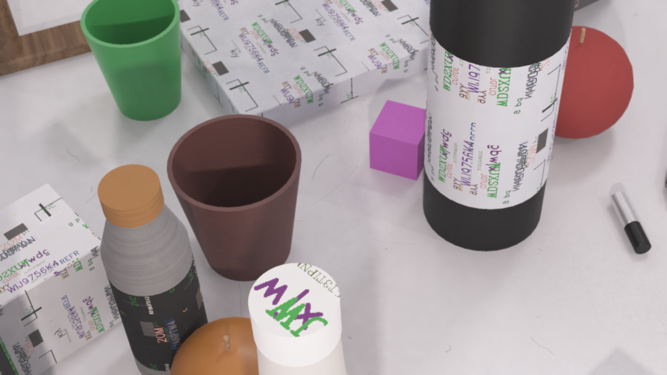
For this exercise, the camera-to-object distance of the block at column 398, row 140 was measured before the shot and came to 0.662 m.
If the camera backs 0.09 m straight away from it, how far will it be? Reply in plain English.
That comes to 0.752 m.
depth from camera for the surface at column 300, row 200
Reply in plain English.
The depth is 0.675 m.
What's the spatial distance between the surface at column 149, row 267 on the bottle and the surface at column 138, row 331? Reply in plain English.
0.055 m
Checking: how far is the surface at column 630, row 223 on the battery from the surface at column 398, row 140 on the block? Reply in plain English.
I get 0.153 m.
